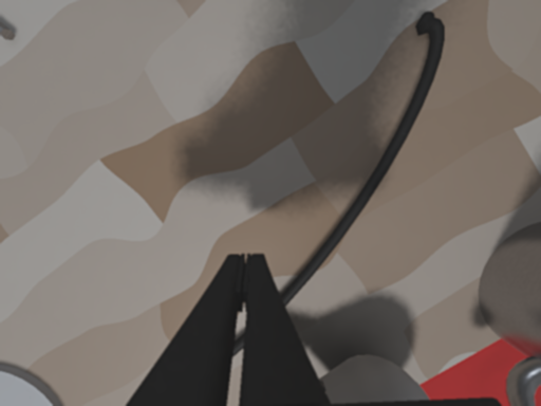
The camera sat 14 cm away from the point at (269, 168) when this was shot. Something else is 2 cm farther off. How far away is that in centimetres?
16
